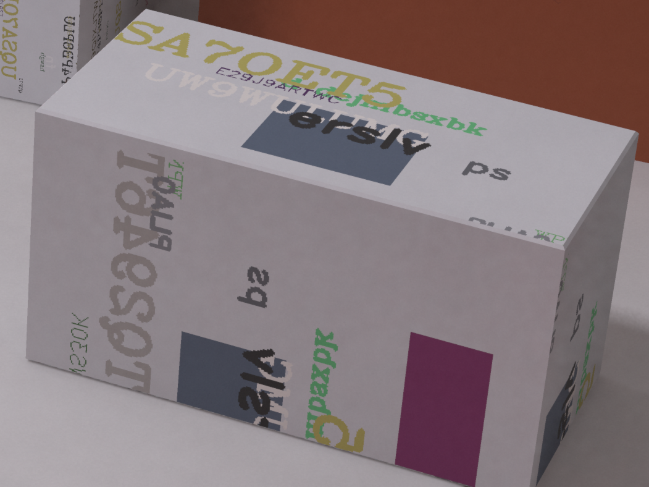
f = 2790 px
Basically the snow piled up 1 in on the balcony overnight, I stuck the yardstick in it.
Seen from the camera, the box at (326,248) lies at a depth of 26.2 in.
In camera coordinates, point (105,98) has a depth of 27 in.
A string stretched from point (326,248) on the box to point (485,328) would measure 1.7 in.
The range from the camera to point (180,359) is 27.4 in.
